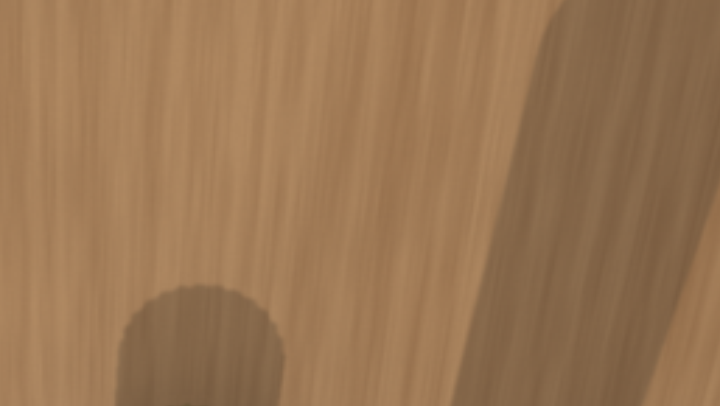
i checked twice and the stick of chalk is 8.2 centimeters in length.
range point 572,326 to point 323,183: 4.3 centimeters
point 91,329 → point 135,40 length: 4.4 centimeters
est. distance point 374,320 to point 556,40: 4.6 centimeters
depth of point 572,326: 15.4 centimeters
